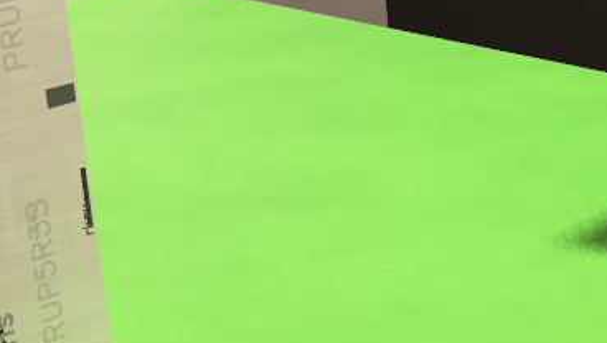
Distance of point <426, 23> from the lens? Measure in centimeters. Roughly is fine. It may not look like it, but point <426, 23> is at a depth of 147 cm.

147 cm

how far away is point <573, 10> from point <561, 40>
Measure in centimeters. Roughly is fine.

about 3 cm

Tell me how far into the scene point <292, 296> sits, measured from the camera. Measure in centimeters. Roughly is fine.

about 71 cm

